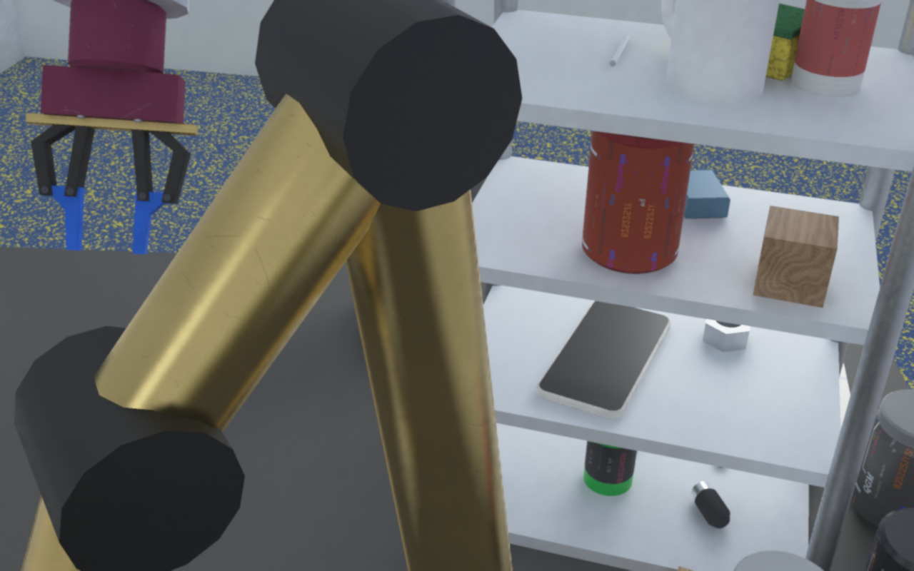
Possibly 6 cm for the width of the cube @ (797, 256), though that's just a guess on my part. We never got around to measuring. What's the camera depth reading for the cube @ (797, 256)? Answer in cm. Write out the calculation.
Real size ≈ 4.9 cm
Edge pixels: (761, 249), (834, 262)
Size in pixels = √((834 - 761)² + (262 - 249)²) = 74 px
Focal length ≈ 1050 px
Depth = focal length · real size / size in pixels = 1050 · 4.9 / 74 = 69.5 cm
